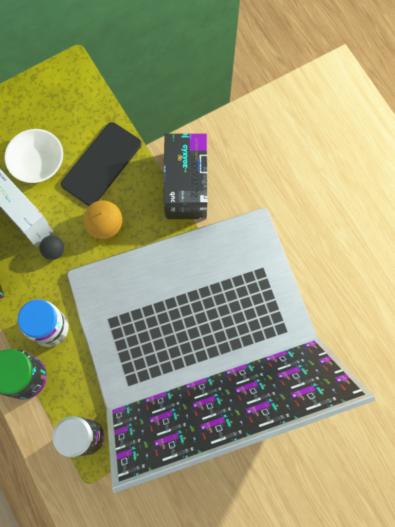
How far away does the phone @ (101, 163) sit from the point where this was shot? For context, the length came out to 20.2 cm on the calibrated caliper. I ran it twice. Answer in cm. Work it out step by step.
Actual size: about 20.2 cm (given)
Endpoints: (75, 197), (127, 131)
Size in pixels = sqrt((127 - 75)^2 + (197 - 131)^2) = 84 px
Focal length: about 660 px
Depth = focal length * actual size / size in pixels = 660 * 20.2 / 84 = 158.7 cm
